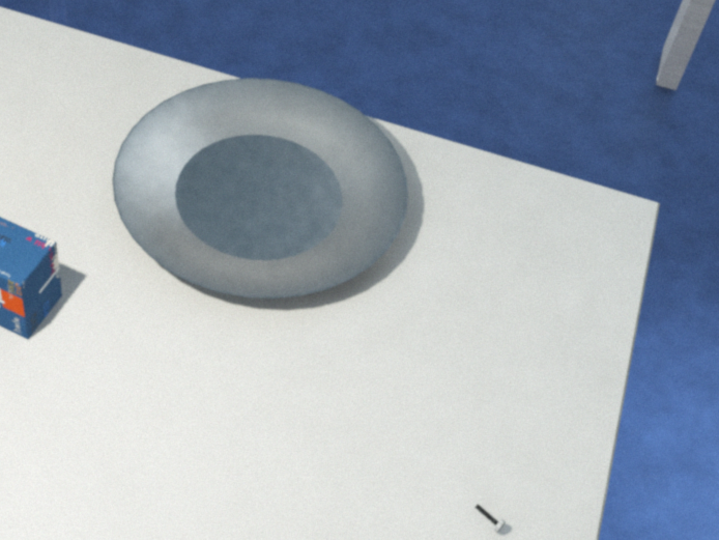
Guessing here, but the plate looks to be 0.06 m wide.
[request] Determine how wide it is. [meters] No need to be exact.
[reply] Roughly 0.25 m
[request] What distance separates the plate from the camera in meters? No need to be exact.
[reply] Roughly 1.01 m
